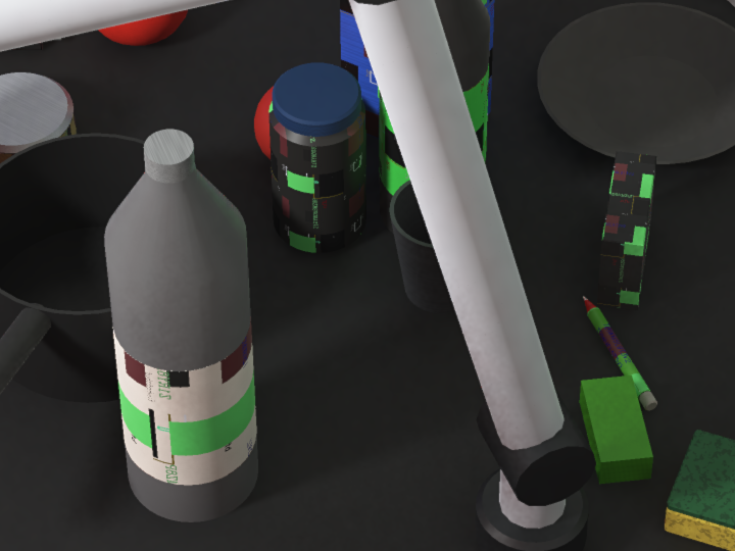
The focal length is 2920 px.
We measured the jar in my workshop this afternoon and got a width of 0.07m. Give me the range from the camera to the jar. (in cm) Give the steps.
Physical size ≈ 7.0 cm (as stated)
Opposite edges: (270, 158), (364, 156)
Size in the image = √((364 − 270)² + (158 − 156)²) = 94 px
Depth = focal length × physical size ÷ size in the image = 2920 × 7.0 ÷ 94 = 217.4 cm
